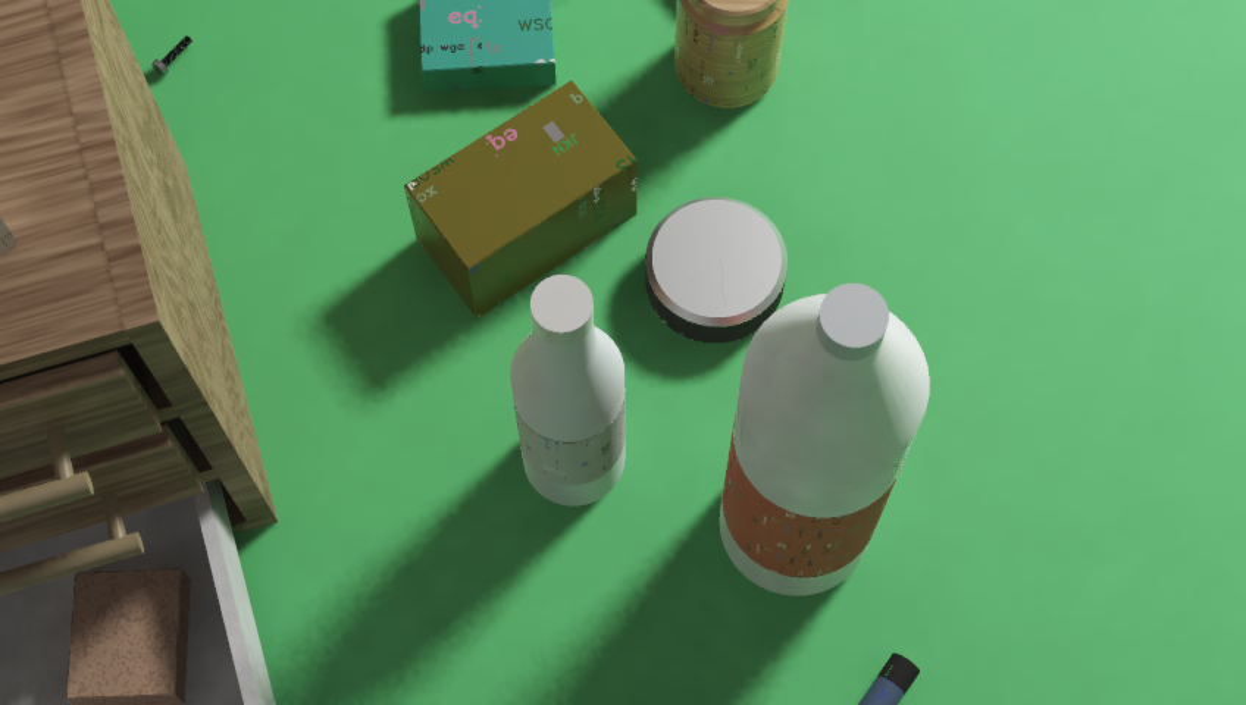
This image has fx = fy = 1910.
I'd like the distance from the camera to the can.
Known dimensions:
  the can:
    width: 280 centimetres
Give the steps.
280 centimetres can't be right, so I'll go by the picture.
Physical span ≈ 8.4 cm
Edges: (645, 270), (786, 270)
Span in the image = 786 − 645 = 141 px
Distance from the camera = focal length × physical span / span in the image = 1910 × 8.4 / 141 = 113.8 cm
